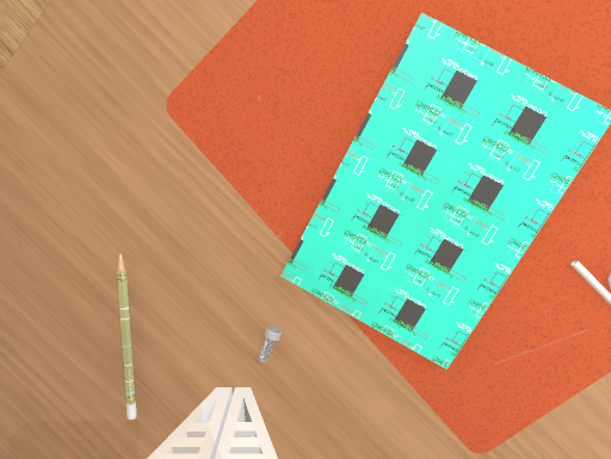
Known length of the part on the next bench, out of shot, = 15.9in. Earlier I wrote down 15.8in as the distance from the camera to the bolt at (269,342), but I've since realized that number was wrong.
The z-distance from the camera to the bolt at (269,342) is 14.4in.
